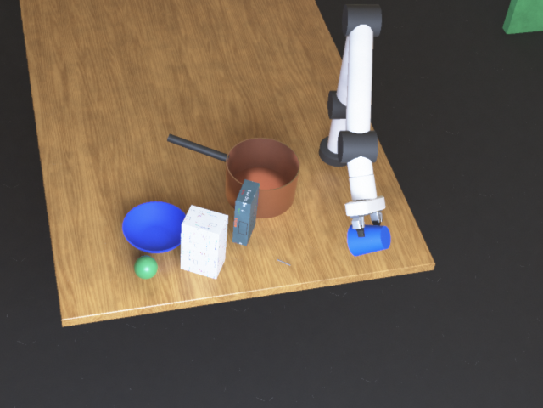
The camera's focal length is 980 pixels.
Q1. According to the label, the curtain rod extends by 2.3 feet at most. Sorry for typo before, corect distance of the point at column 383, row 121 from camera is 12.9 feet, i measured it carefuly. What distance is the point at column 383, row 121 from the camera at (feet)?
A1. 12.9

